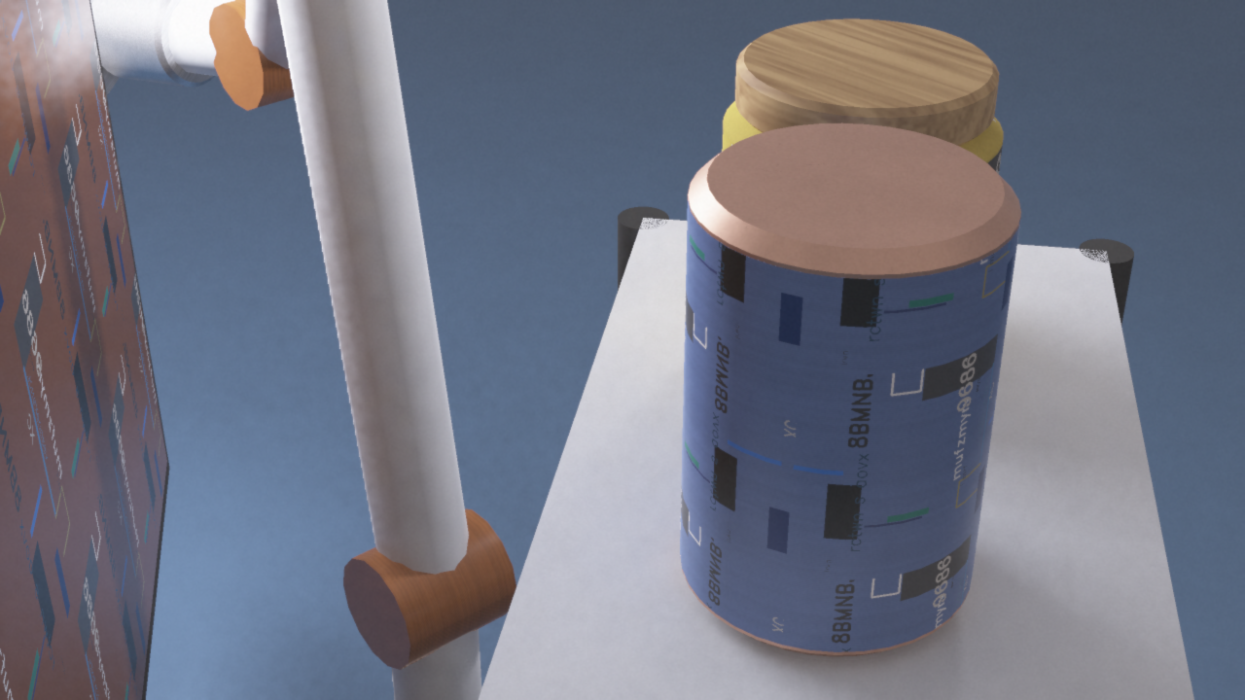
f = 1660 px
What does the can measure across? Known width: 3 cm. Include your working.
Actual size = 3.0 cm (from the question)
No estimate is needed, so the answer is 3.0 cm.
